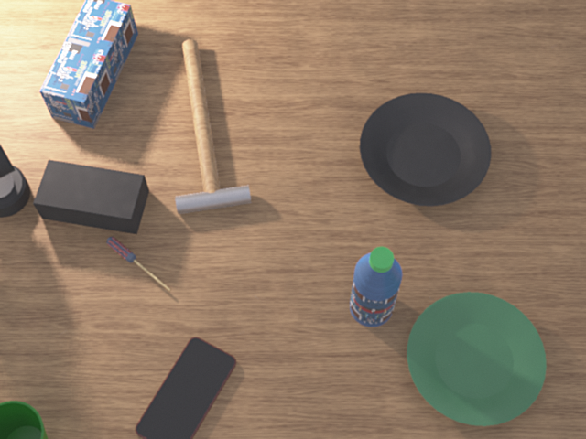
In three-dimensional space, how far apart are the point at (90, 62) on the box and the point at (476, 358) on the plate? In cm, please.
72.4
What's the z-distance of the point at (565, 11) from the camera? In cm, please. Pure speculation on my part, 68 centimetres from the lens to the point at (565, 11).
148.4
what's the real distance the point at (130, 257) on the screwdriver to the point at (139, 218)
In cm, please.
6.5
